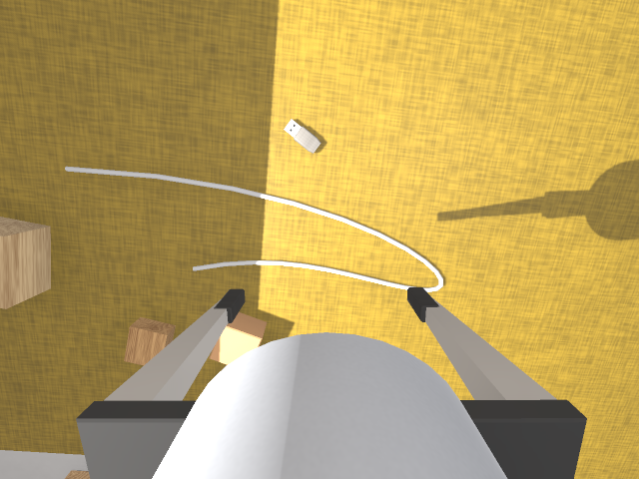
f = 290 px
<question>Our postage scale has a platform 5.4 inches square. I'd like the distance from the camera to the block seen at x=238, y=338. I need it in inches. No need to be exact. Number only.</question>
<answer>11</answer>
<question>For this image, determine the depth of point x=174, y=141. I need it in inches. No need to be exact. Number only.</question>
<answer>11</answer>
